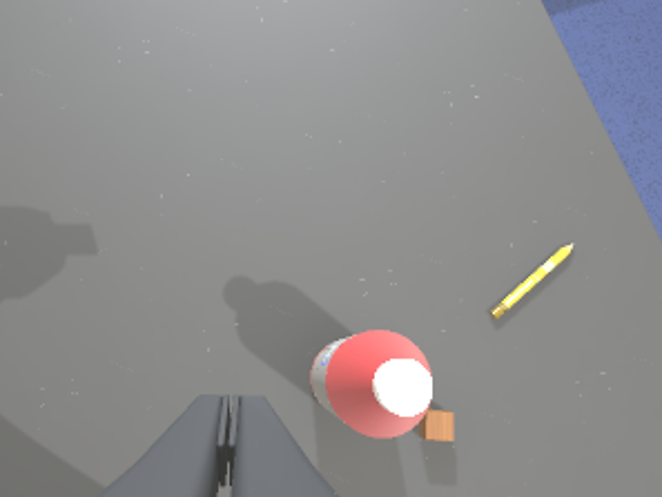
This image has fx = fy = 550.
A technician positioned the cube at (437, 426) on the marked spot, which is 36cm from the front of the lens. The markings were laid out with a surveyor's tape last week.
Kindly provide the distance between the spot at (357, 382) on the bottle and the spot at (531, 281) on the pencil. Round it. 20cm
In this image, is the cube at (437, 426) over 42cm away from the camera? Nope
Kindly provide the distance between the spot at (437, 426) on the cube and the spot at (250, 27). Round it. 32cm
